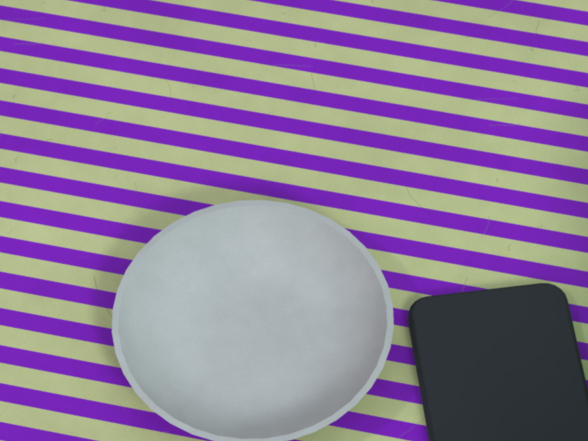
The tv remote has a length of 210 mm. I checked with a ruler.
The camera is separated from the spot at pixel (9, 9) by 1105 mm.
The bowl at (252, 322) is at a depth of 1001 mm.
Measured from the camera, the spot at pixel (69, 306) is 1012 mm away.
